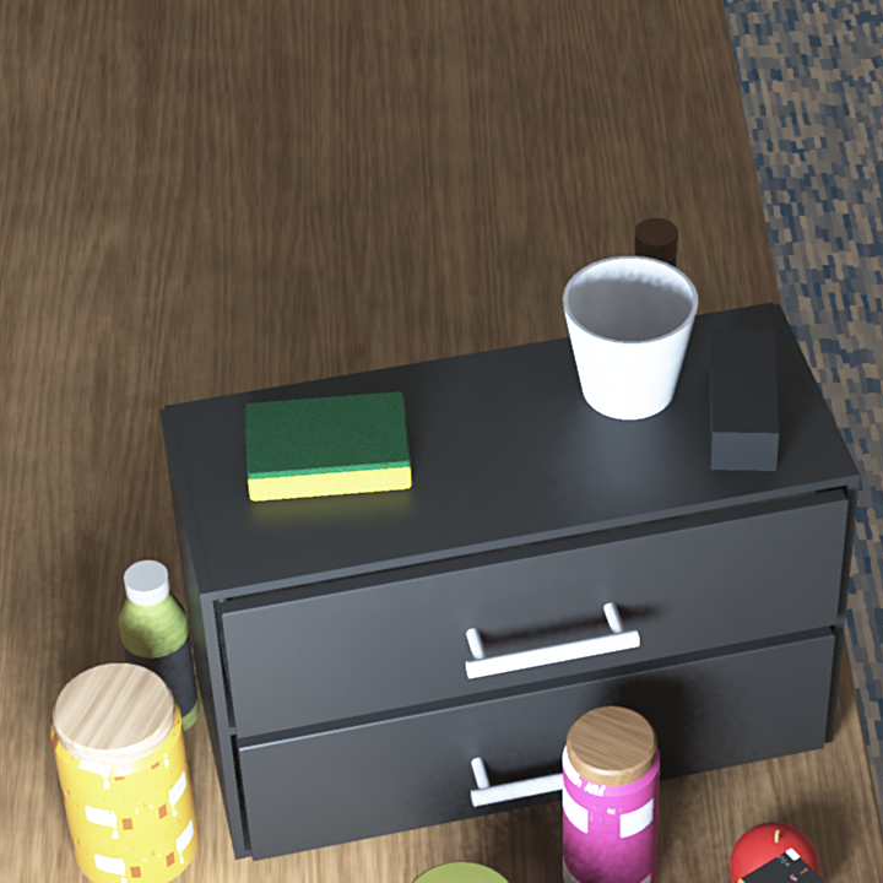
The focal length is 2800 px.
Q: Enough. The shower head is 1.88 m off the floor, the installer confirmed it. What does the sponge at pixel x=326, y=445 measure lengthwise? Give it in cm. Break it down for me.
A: Distance ≈ 179.5 cm
Opposite edges: (247, 452), (407, 439)
Size in the image = √((407 − 247)² + (452 − 439)²) = 161 px
Actual size = distance × size in the image ÷ focal length = 179.5 × 161 ÷ 2800 = 10.3 cm
